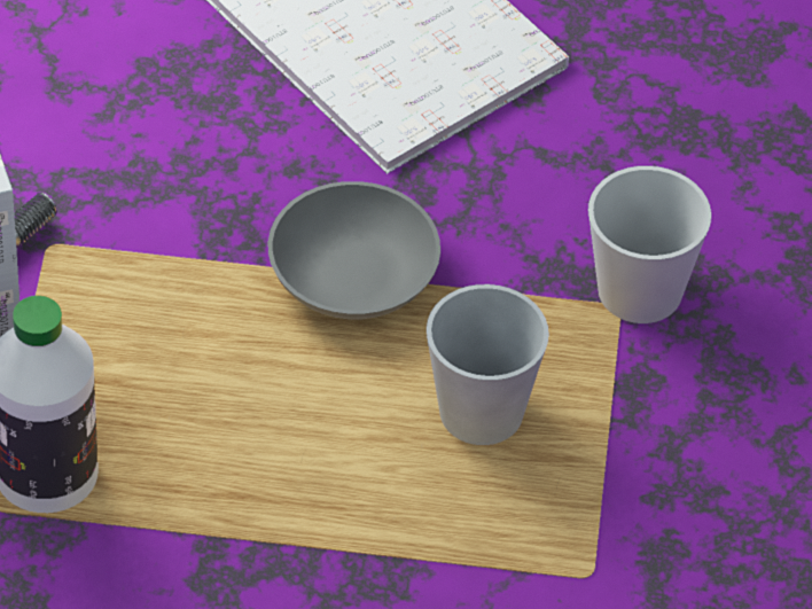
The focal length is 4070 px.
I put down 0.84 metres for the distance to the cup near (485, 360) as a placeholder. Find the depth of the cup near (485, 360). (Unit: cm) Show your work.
Real span: about 10.4 cm
Endpoints: (487, 285), (487, 444)
Span in pixels = 444 - 285 = 159 px
Depth = focal length * real span / span in pixels = 4070 * 10.4 / 159 = 266.2 cm
